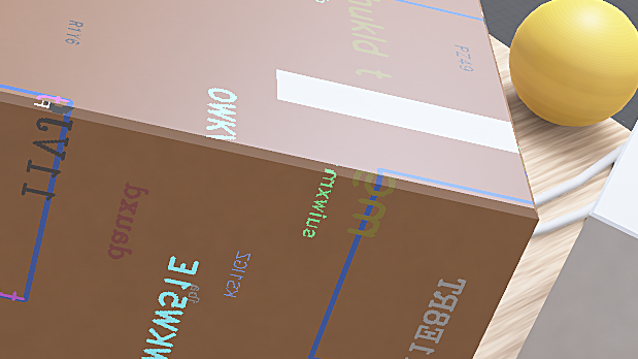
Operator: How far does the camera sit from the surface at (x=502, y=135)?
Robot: About 173mm.
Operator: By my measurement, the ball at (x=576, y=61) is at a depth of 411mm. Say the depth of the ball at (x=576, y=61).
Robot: That's 411mm.
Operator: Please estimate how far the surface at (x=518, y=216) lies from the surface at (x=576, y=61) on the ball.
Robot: 262mm
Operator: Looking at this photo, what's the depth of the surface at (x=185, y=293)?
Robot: Depth: 162mm.
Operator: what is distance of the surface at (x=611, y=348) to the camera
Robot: 315mm.
